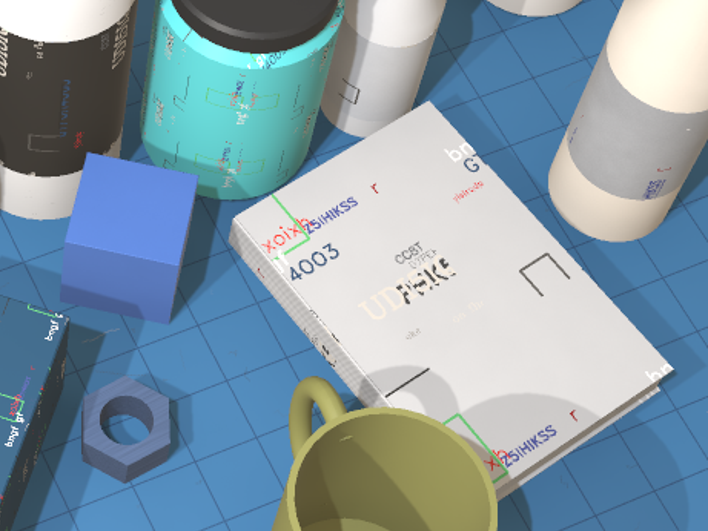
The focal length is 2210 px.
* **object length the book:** 7 inches
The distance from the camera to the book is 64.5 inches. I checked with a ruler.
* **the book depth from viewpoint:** 64.5 inches
